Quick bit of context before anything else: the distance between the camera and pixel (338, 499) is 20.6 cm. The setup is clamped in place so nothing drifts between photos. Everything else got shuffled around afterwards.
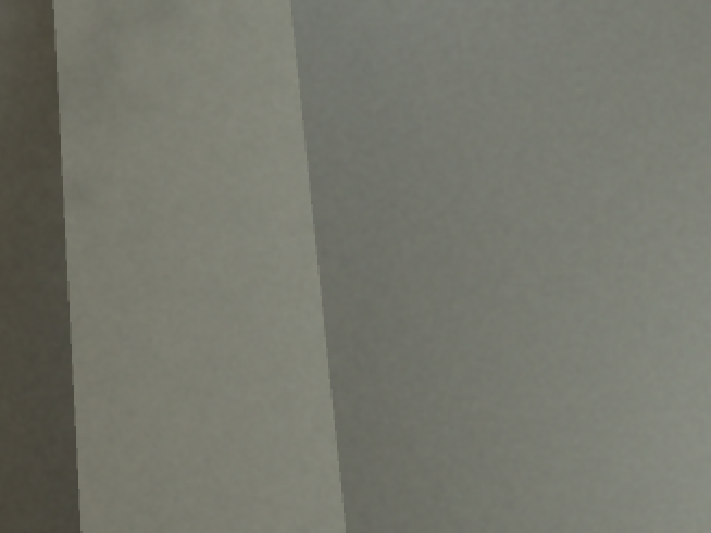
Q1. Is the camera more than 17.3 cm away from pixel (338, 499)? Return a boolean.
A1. true

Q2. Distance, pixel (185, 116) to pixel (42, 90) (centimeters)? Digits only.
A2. 20.3

